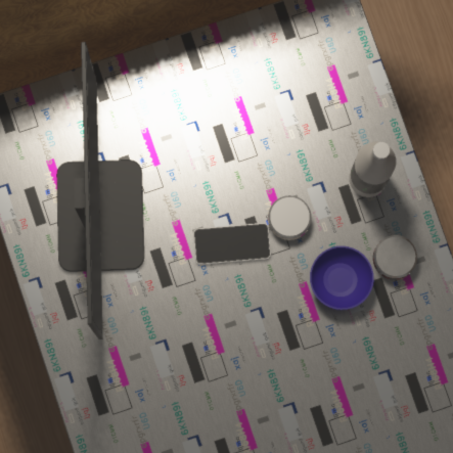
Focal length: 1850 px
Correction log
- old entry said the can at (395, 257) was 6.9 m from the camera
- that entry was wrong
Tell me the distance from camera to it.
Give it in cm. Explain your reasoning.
Actual size ≈ 8.4 cm
Endpoints: (373, 257), (416, 257)
Apparent size = 416 − 373 = 43 px
Depth = focal length × actual size / apparent size = 1850 × 8.4 / 43 = 361.4 cm
